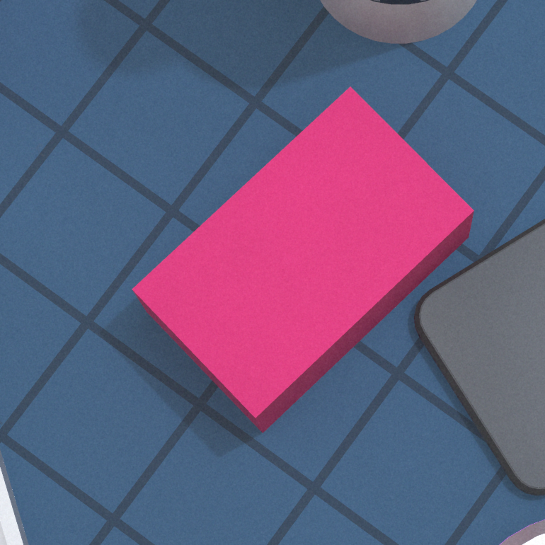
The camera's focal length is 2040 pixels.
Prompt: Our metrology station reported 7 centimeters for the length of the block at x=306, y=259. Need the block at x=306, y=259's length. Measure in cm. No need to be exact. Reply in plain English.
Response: It's 7 centimeters long.

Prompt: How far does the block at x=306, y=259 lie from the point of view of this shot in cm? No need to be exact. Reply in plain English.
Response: The camera is 47 centimeters from the block at x=306, y=259.

